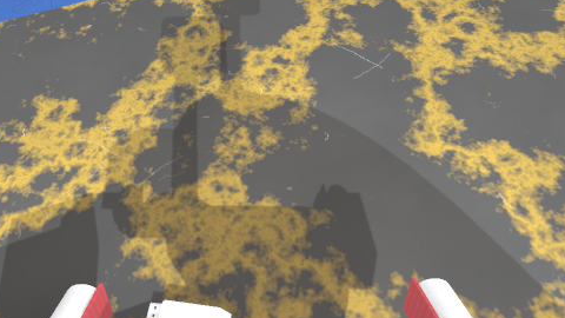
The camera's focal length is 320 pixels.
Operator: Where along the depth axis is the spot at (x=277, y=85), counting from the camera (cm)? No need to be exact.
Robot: 23
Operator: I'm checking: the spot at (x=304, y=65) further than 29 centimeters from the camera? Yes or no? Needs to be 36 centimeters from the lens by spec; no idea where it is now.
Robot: No
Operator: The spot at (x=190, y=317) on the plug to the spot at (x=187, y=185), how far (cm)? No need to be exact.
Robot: 8
